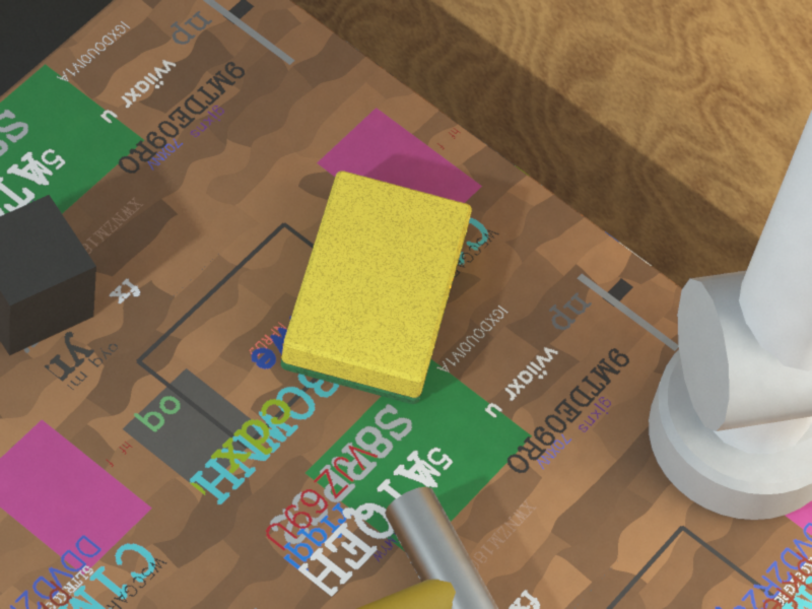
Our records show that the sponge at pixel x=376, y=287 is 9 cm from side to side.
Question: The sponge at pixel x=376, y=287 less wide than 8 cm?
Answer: No

